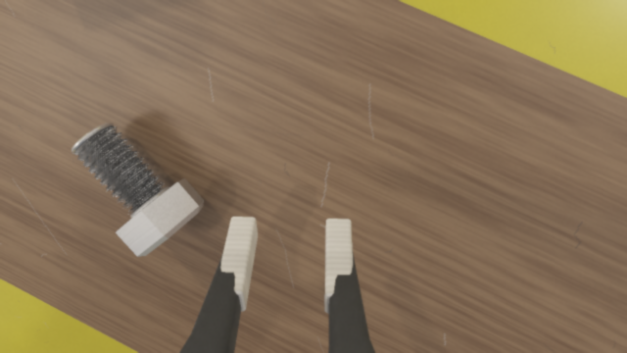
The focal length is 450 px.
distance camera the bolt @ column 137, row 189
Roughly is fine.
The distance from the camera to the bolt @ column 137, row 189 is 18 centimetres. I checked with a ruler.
18 centimetres
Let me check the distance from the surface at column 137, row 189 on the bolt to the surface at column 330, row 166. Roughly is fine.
8 centimetres
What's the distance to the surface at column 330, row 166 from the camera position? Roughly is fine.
18 centimetres
